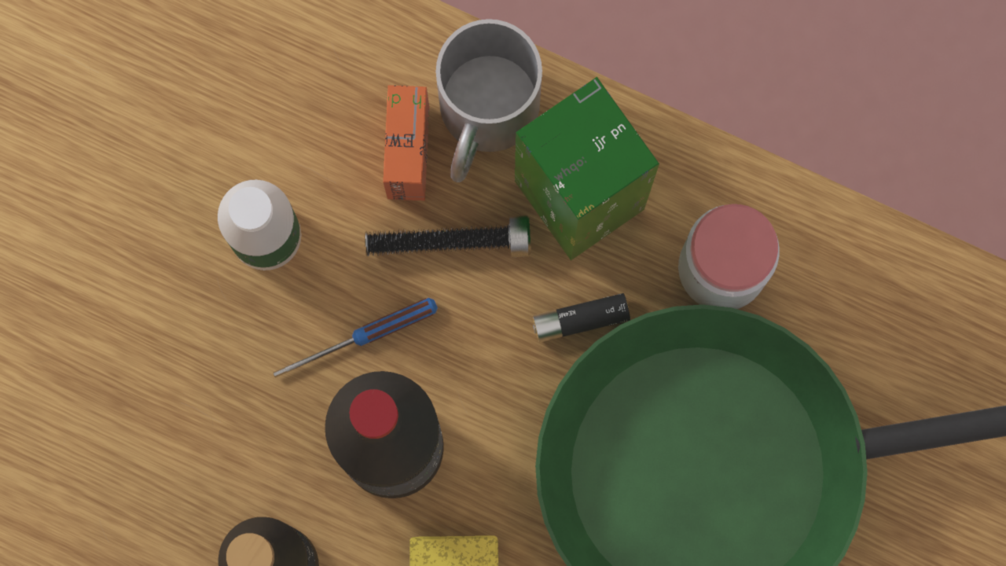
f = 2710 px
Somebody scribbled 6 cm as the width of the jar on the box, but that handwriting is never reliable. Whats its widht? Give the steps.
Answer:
Distance ≈ 191.3 cm
Endpoints: (686, 238), (771, 276)
Apparent size = sqrt((771 - 686)^2 + (276 - 238)^2) = 93 px
True size = distance * apparent size / focal length = 191.3 * 93 / 2710 = 6.6 cm
